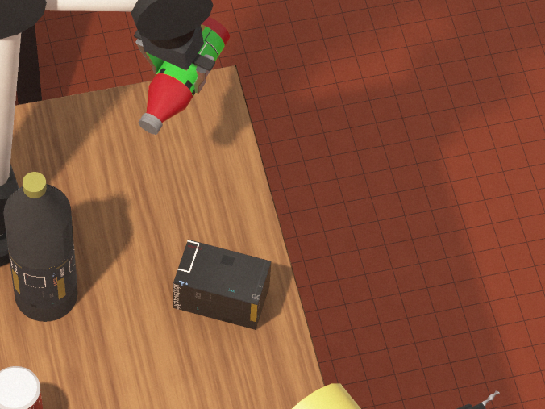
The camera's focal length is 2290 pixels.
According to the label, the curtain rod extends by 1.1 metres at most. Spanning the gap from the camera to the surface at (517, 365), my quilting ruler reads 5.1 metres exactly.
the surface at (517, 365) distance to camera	5.1 metres
